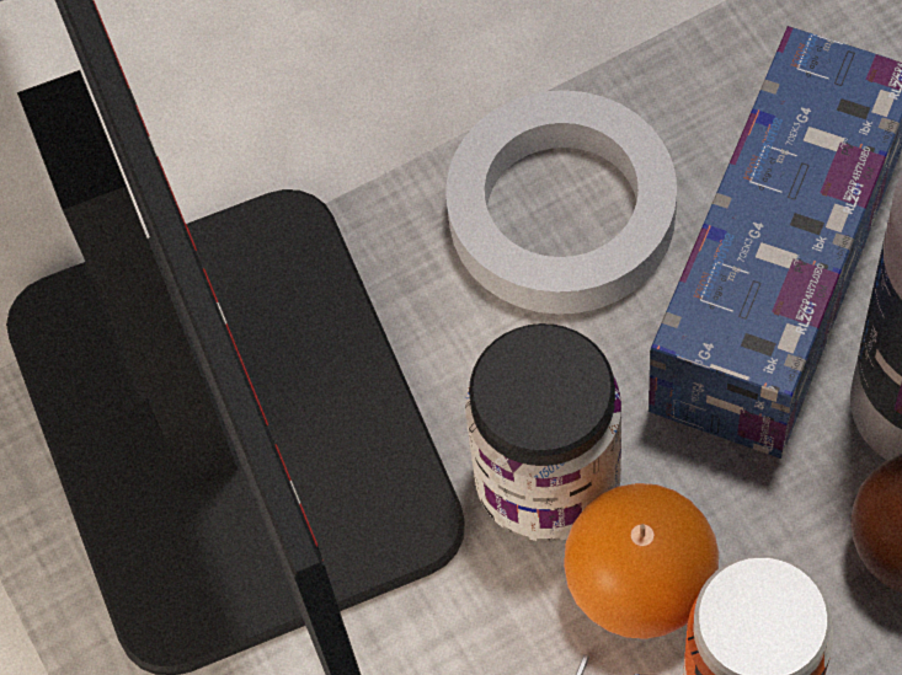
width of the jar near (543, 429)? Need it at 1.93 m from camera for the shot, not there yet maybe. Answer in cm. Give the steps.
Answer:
Depth ≈ 100.3 cm
Edges: (468, 432), (620, 432)
Size in the image = 620 − 468 = 152 px
Focal length ≈ 2280 px
True size = depth × size in the image ÷ focal length = 100.3 × 152 ÷ 2280 = 6.7 cm
